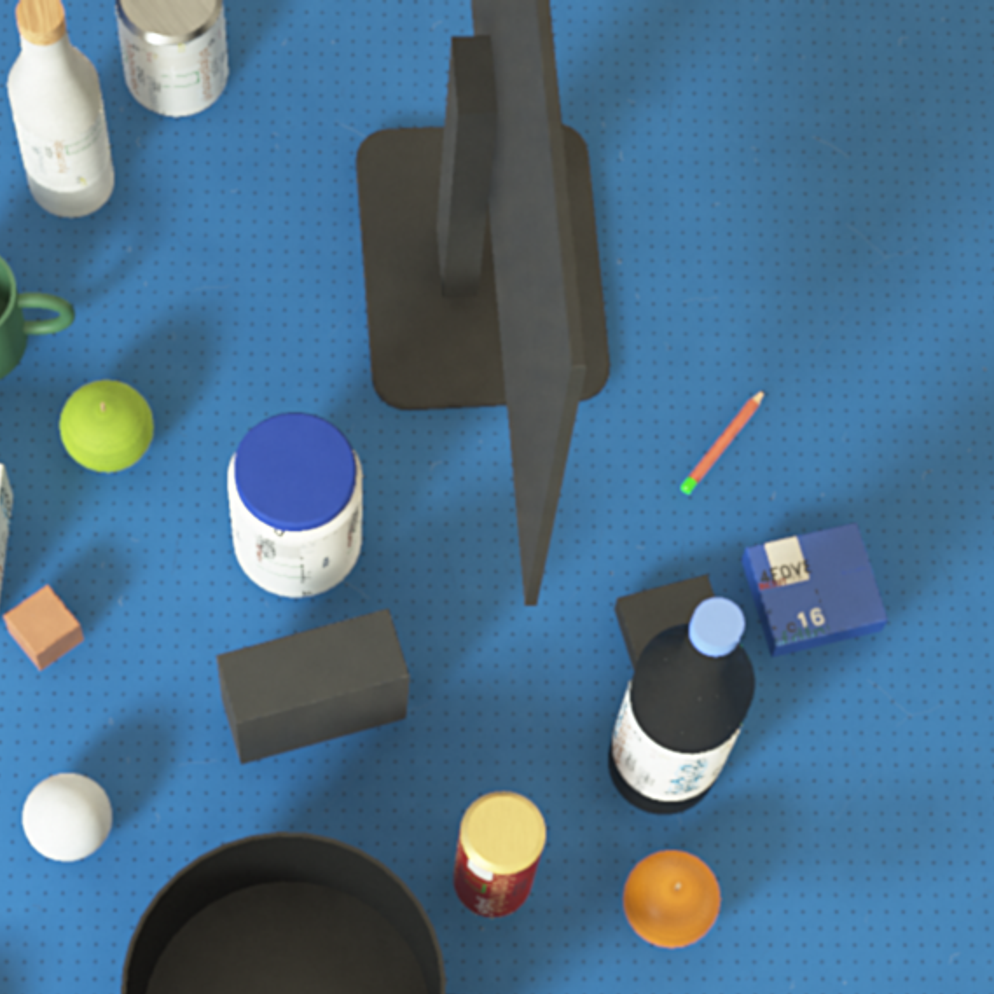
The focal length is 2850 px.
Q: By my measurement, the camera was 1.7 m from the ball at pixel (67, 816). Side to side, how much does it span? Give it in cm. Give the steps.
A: Distance from the camera = 170.0 cm (given)
Edge pixels: (37, 847), (97, 787)
Size in the image = sqrt((97 - 37)^2 + (847 - 787)^2) = 85 px
Actual size = distance from the camera * size in the image / focal length = 170.0 * 85 / 2850 = 5.1 cm
